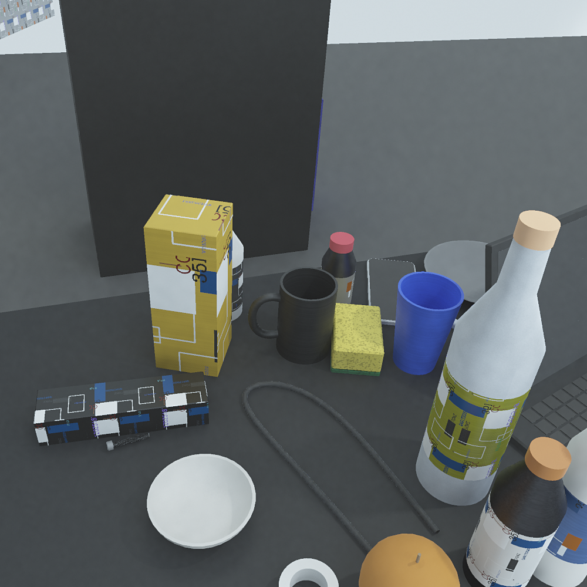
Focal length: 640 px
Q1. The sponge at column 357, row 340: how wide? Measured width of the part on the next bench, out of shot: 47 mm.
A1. 61 mm

